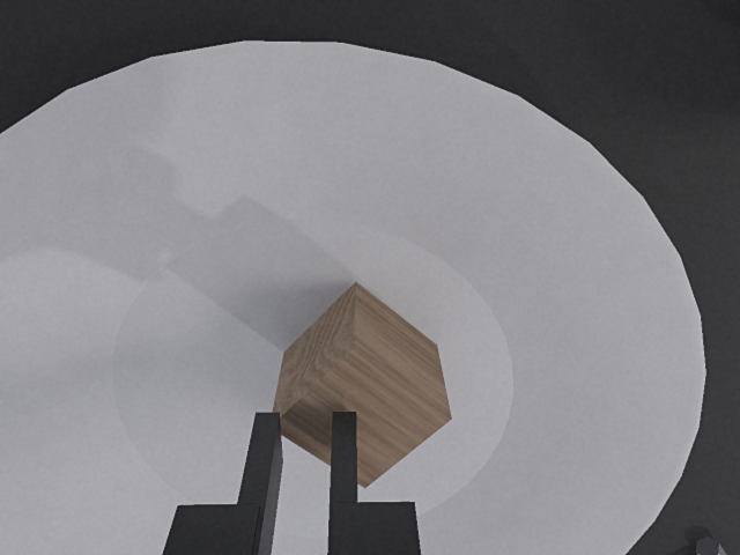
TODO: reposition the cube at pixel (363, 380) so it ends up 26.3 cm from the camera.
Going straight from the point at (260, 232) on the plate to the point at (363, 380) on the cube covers 4.8 cm.
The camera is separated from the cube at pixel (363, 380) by 13.9 cm.
